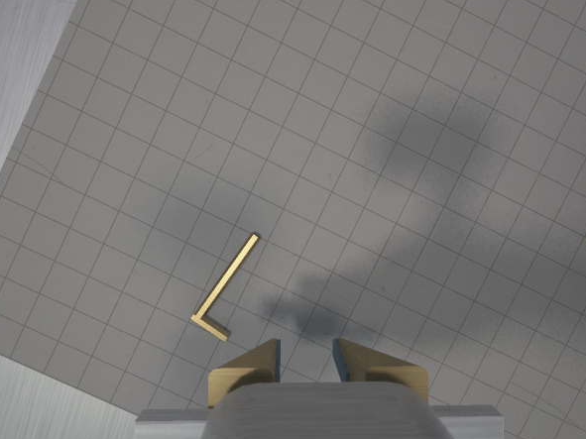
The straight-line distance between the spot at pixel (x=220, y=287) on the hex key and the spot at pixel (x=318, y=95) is 112 mm.
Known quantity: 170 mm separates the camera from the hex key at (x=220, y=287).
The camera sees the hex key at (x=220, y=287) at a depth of 170 mm.
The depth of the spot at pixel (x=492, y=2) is 169 mm.
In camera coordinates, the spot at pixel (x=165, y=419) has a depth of 87 mm.
